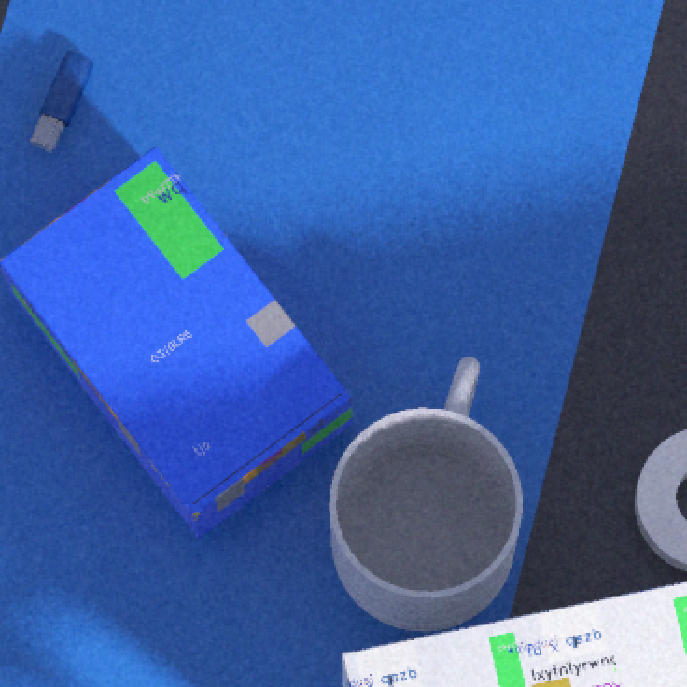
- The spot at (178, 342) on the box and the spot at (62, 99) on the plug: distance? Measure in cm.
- 16 centimetres
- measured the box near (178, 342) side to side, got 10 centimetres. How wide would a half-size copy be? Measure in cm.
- 5 centimetres
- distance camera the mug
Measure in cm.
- 202 centimetres
